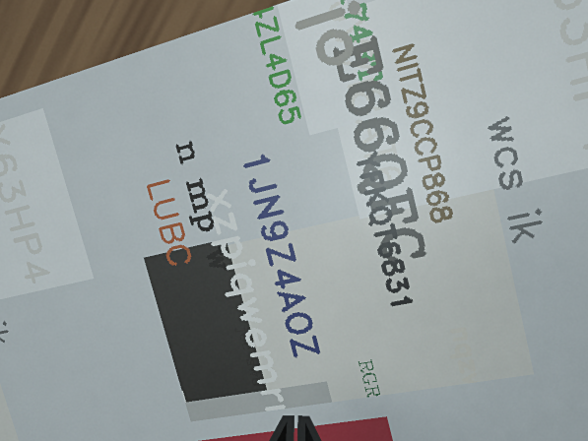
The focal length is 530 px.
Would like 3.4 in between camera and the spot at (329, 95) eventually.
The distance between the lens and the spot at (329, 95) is 5.8 in.
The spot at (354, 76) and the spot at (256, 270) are 2.5 in apart.
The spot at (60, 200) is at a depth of 6.7 in.
